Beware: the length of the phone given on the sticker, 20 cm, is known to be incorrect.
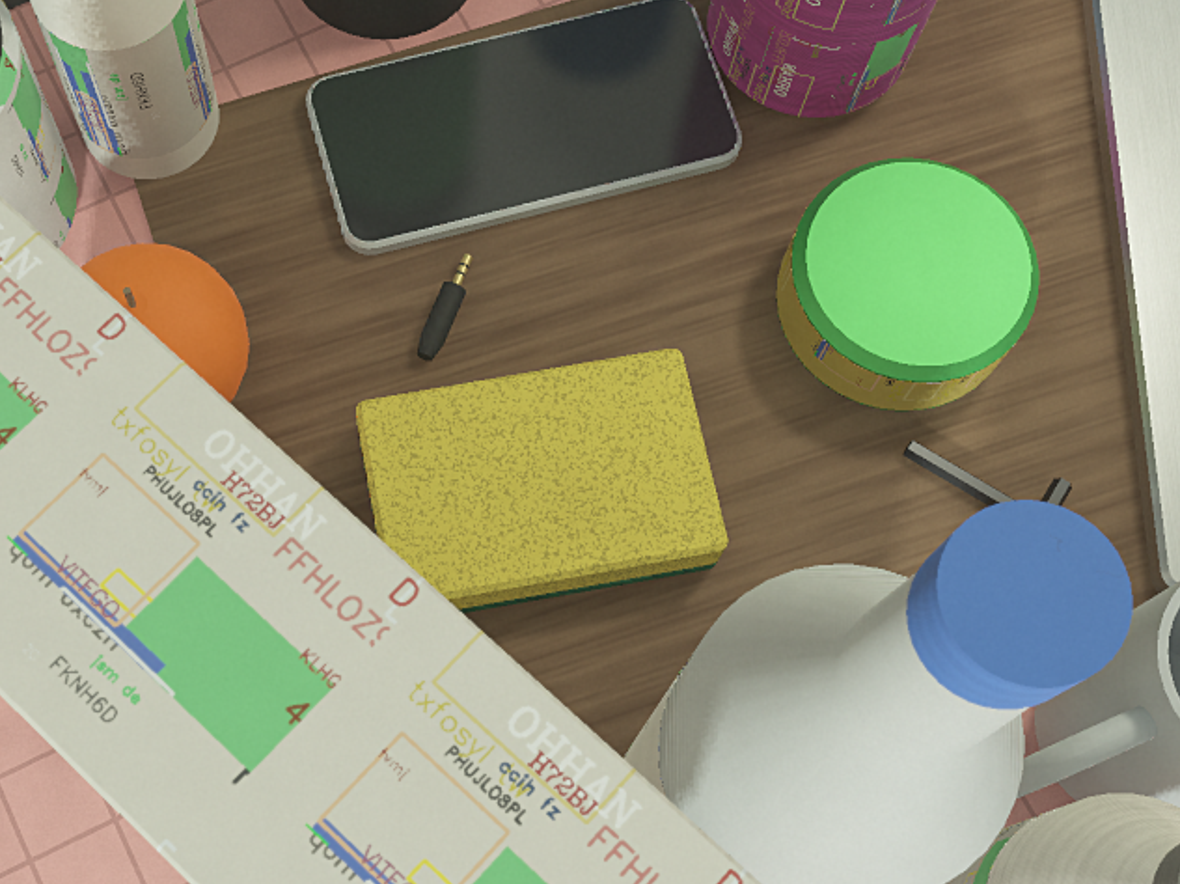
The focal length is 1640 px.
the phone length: 15 cm
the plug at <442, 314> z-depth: 58 cm
